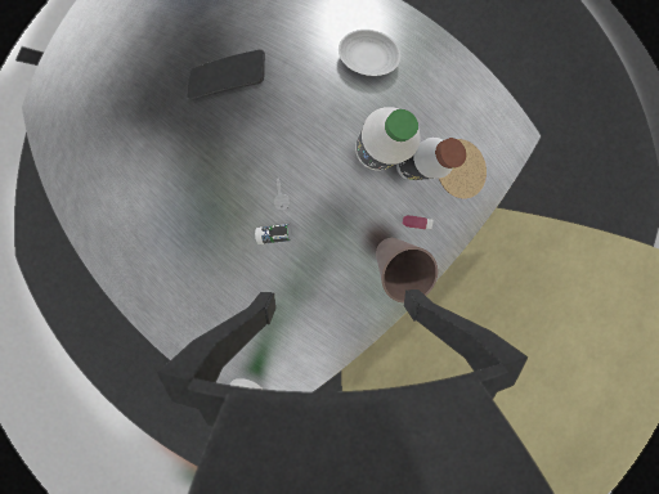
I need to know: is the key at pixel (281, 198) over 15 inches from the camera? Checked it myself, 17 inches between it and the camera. yes
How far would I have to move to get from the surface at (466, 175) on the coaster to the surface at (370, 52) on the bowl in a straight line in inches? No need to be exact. 13 inches
